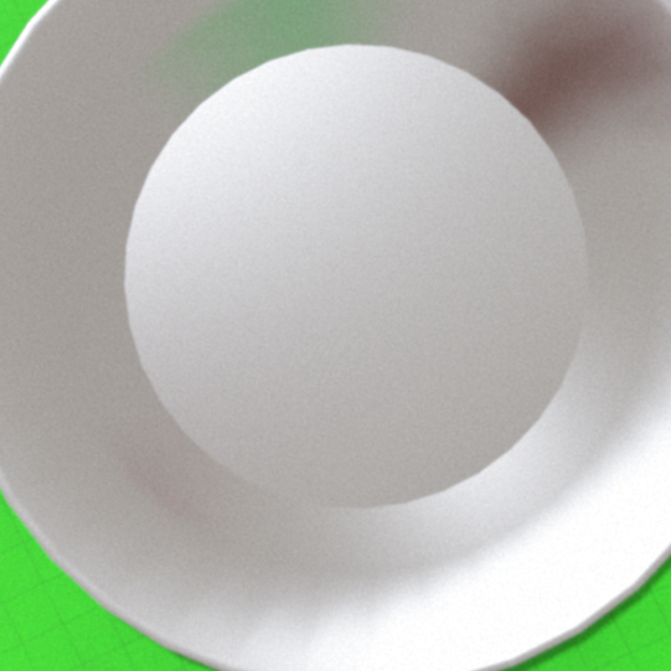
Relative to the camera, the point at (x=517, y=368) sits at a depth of 0.66 m.
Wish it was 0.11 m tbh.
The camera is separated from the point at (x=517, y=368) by 0.66 m.
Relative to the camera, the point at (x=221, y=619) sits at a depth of 0.64 m.
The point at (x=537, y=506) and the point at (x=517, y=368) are 0.04 m apart.
